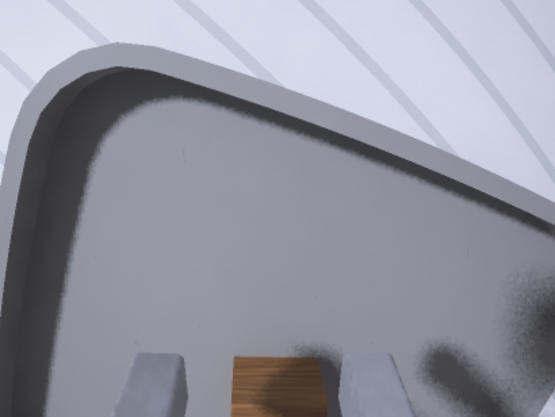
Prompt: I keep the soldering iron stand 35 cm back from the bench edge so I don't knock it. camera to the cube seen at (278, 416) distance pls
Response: roughly 15.5 cm

